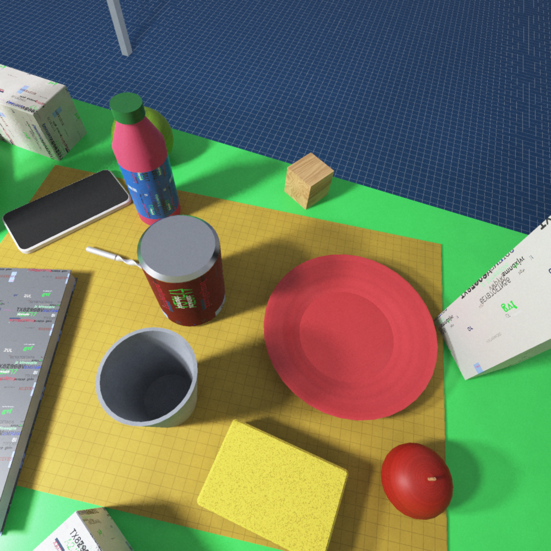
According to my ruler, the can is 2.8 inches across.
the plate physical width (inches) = 7.2
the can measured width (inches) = 2.8
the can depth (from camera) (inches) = 12.7
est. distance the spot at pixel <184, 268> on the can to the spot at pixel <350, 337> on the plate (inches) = 7.9
